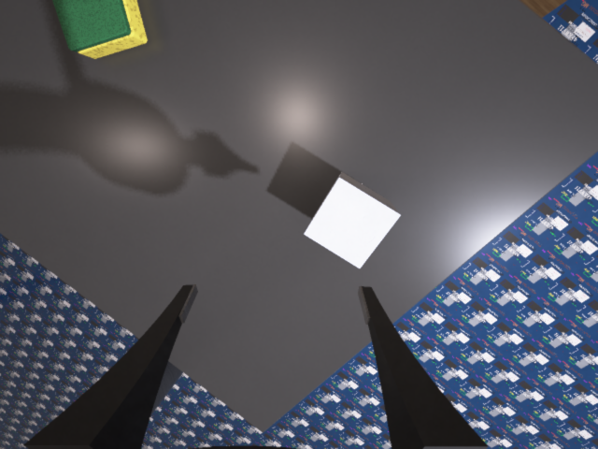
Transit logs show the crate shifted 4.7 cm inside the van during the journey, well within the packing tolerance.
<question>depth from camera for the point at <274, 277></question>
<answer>Maybe 27.5 cm.</answer>
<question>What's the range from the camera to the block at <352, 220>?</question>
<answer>It's about 18.8 cm away.</answer>
